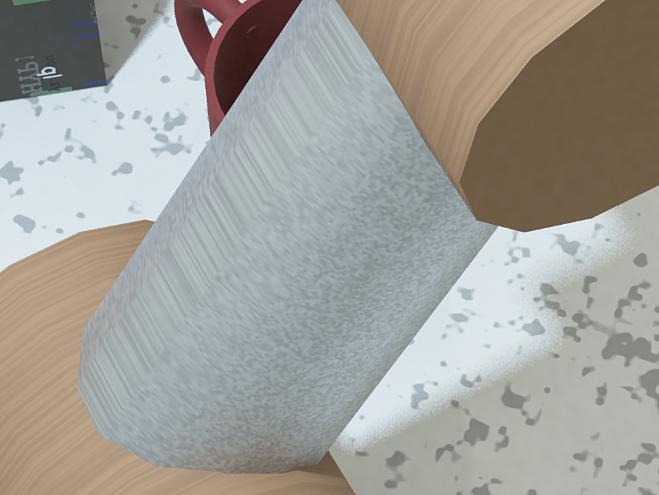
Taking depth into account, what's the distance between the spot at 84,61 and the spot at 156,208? Between the spot at 84,61 and the spot at 156,208, the distance is 0.059 metres.
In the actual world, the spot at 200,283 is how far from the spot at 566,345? A string stretched from the spot at 200,283 to the spot at 566,345 would measure 0.285 metres.
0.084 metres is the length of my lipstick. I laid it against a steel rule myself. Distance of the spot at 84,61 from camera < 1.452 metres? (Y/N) Y
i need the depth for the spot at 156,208 The z-distance from the camera to the spot at 156,208 is 1.099 metres.
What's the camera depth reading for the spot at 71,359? The depth of the spot at 71,359 is 0.853 metres.
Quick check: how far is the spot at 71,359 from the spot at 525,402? A string stretched from the spot at 71,359 to the spot at 525,402 would measure 0.245 metres.
